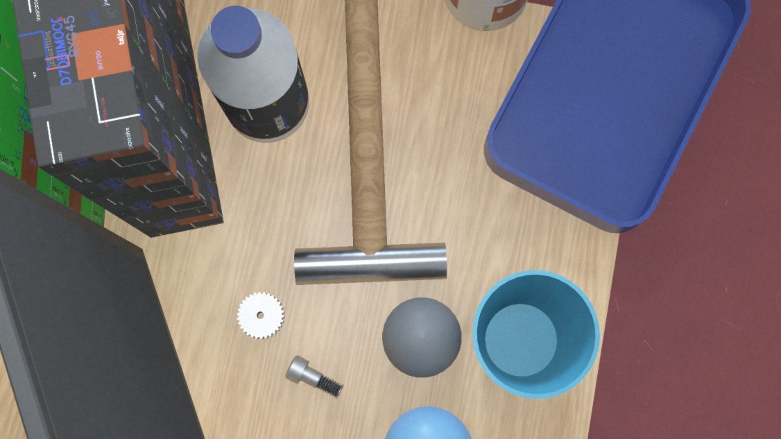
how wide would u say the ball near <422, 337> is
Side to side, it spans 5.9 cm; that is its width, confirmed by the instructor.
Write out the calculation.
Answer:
Physical size ≈ 5.9 cm, as given
No estimate is needed, so the answer is 5.9 cm.
